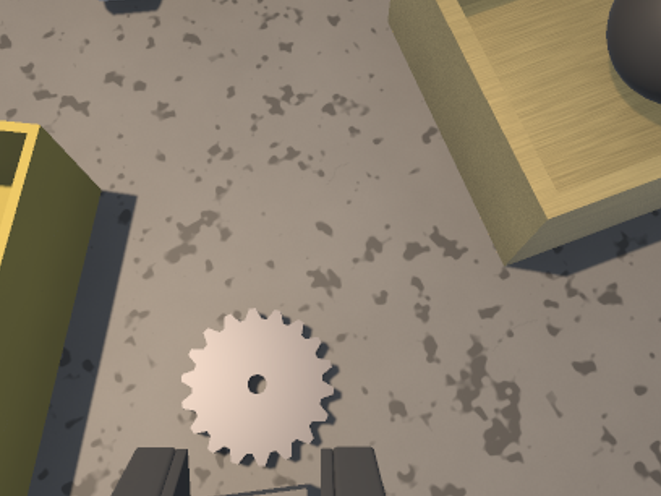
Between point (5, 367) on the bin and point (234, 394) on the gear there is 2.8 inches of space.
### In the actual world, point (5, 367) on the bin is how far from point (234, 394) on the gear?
2.8 inches

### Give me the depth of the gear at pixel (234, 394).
8.9 inches

